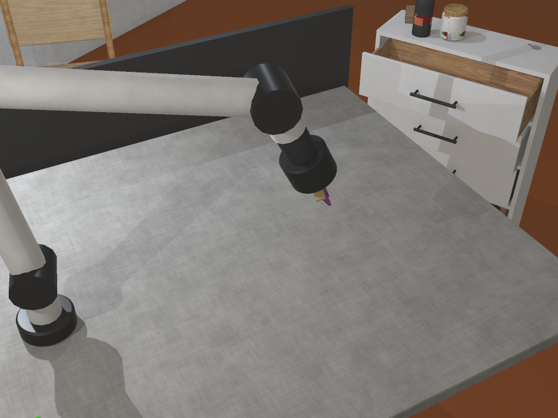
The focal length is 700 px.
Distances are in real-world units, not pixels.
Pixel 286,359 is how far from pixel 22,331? That's roughly 0.451 m.
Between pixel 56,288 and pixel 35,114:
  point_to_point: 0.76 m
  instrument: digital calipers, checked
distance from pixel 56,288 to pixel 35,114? I'll go with the given 0.76 m.
